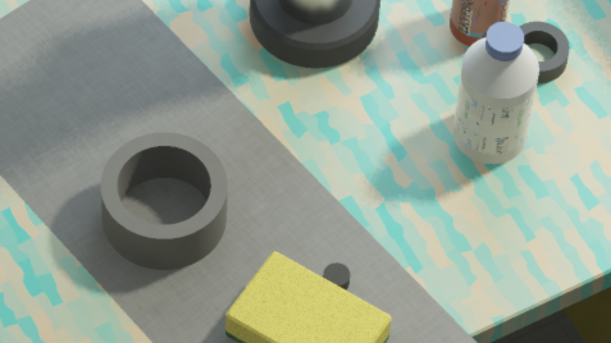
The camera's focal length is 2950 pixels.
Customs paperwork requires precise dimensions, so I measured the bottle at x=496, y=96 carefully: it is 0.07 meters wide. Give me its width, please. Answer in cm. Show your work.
Actual size = 7.0 cm (given)
Answer: 7.0 cm
